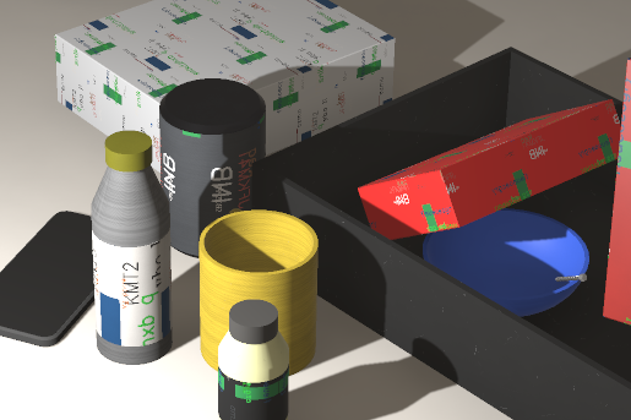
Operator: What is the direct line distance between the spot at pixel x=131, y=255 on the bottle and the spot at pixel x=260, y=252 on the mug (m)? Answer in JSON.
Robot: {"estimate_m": 0.11}
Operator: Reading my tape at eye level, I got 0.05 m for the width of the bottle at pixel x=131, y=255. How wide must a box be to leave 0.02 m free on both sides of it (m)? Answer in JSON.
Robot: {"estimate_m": 0.09}
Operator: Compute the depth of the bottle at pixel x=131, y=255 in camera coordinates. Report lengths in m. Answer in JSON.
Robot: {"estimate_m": 1.49}
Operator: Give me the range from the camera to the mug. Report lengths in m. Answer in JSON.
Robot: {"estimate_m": 1.56}
